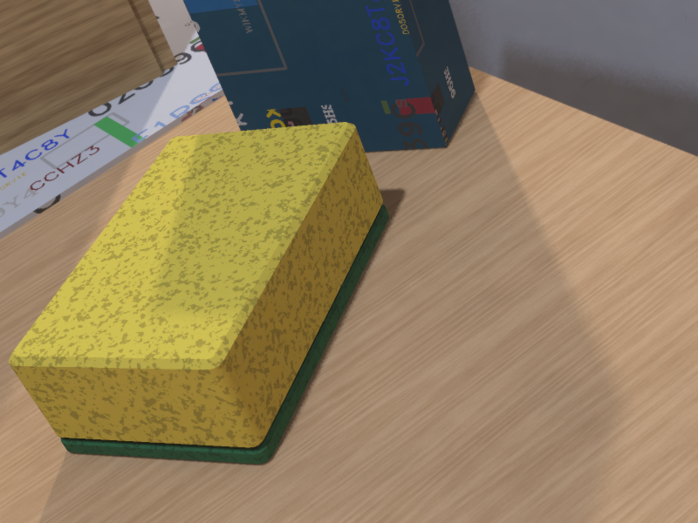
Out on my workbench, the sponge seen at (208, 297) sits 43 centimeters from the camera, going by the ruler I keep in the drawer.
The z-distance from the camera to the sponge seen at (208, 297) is 43 centimeters.
